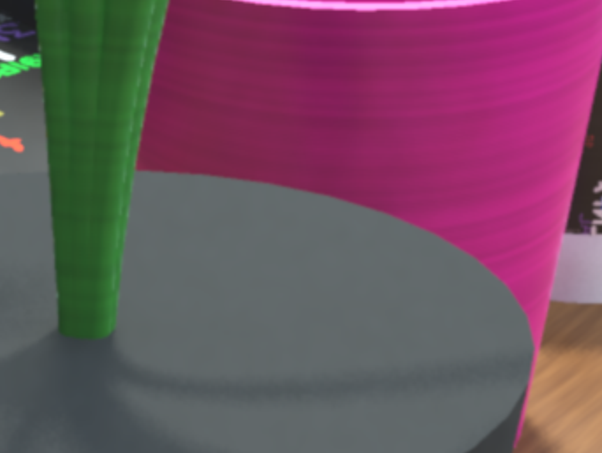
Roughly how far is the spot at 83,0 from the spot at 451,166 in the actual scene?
0.15 m
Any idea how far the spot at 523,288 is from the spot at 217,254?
0.14 m
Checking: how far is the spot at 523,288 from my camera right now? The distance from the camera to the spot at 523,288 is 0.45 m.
0.45 m
